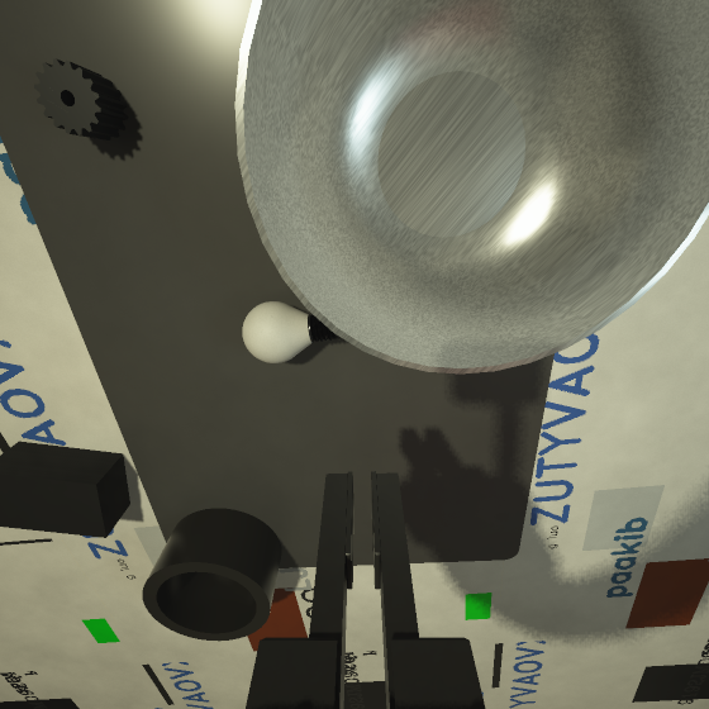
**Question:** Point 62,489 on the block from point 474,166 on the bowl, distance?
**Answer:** ~33.4cm

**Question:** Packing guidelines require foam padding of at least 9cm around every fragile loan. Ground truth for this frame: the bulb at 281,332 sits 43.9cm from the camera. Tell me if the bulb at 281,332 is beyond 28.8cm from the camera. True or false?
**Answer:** true

